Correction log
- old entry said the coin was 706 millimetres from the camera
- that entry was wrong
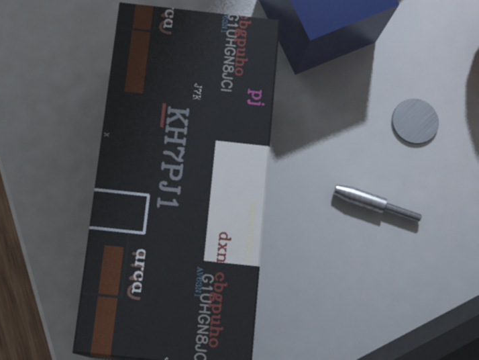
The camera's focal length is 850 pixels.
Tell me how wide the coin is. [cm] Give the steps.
Distance ≈ 41.3 cm
Opposite edges: (392, 121), (438, 121)
Apparent size = 438 − 392 = 46 px
Physical size = distance × apparent size / focal length = 41.3 × 46 / 850 = 2.2 cm
